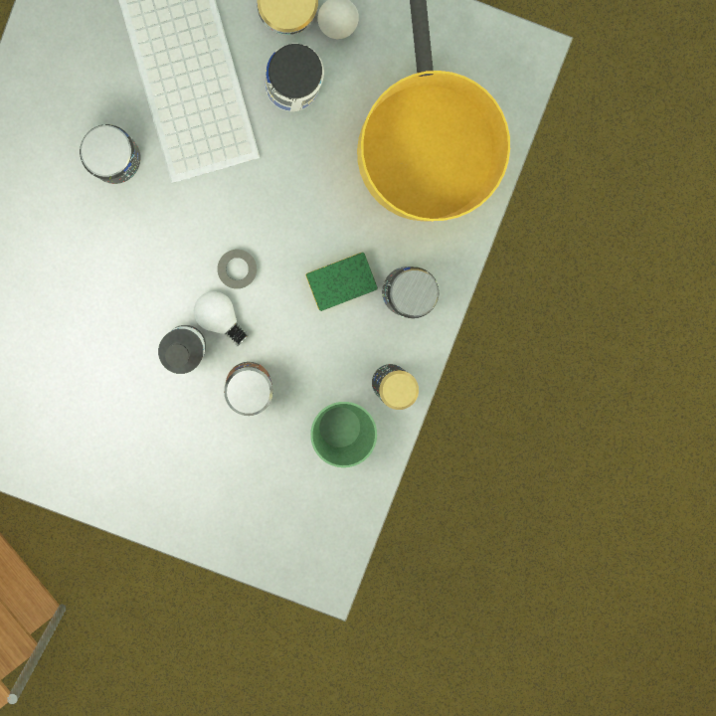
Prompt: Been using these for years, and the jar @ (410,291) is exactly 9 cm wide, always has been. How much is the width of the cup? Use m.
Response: 0.11 m

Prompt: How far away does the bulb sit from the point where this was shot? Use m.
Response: 2.41 m

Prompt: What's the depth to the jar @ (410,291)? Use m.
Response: 2.35 m

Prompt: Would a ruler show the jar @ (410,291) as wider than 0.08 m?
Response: yes

